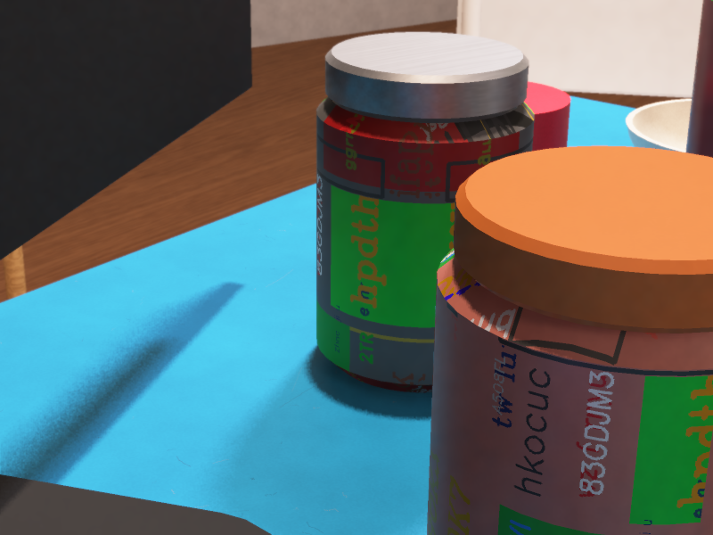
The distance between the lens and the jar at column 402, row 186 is 40 centimetres.
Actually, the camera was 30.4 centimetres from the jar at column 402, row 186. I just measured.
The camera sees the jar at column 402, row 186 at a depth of 30.4 centimetres.
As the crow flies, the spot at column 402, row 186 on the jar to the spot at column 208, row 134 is 236.8 centimetres.
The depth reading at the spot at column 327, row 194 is 31.9 centimetres.
